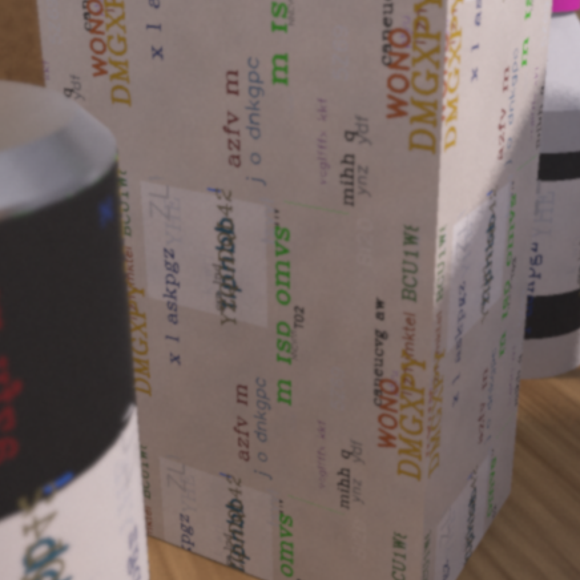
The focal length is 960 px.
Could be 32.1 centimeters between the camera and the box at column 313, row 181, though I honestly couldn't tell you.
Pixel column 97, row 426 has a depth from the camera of 11 centimeters.
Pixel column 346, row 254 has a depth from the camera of 18.9 centimeters.
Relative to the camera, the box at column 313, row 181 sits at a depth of 18.7 centimeters.
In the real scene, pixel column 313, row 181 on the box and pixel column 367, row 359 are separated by 3.8 centimeters, point to point.
